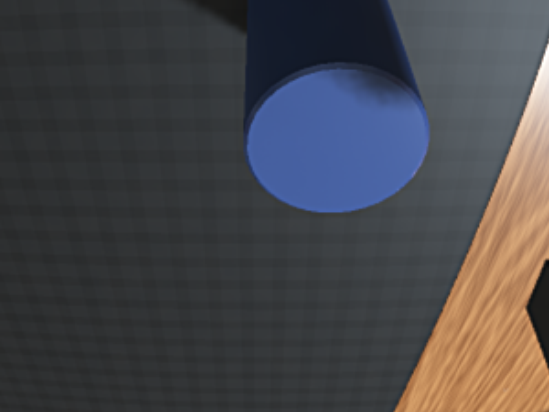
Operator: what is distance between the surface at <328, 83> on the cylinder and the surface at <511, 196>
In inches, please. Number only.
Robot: 5.2
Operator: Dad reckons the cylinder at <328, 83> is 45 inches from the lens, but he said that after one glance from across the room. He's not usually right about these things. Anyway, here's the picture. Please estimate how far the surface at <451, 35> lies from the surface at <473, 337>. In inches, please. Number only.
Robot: 5.8
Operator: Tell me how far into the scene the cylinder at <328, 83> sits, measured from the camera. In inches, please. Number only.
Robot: 5.2
